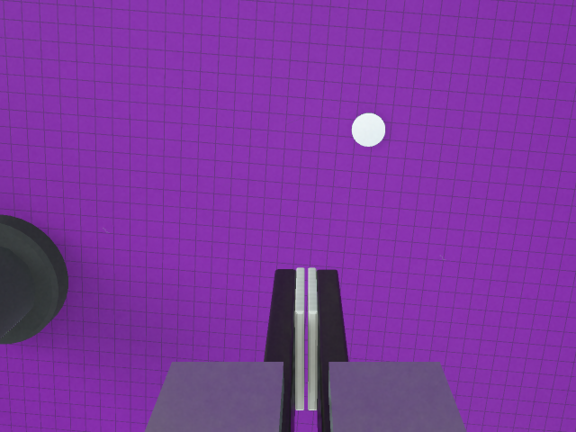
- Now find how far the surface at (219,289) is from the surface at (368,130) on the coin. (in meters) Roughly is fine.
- Roughly 0.15 m.
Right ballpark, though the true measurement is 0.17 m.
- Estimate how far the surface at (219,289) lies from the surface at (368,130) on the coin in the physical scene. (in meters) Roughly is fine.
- 0.17 m
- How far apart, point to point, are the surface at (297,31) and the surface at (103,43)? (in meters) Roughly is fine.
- Straight line: 0.14 m.
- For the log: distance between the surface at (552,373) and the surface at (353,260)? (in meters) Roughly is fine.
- Straight line: 0.19 m.
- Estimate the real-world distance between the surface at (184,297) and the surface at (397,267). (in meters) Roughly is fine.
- It comes to 0.17 m.
